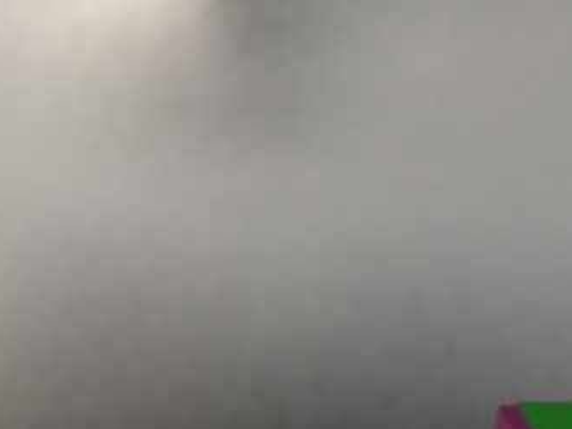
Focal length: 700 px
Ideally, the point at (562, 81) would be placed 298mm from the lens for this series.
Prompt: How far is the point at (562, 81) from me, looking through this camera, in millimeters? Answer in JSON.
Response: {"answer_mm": 180}

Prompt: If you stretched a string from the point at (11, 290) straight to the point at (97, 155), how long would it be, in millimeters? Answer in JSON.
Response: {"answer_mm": 46}

